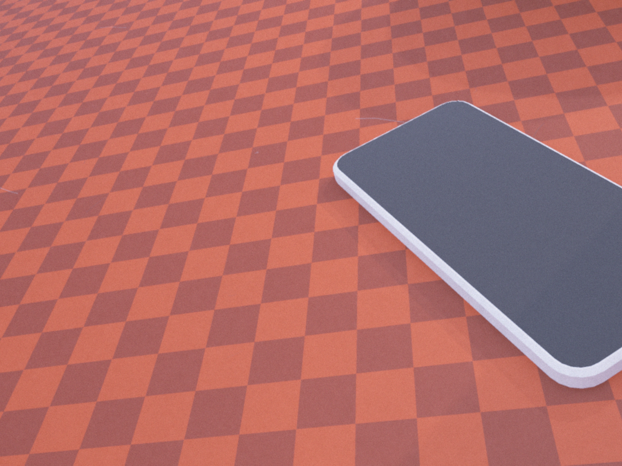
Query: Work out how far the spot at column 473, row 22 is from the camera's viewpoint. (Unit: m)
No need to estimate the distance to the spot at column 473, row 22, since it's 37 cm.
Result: 0.37 m
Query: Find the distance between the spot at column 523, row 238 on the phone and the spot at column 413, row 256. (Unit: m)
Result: 0.04 m
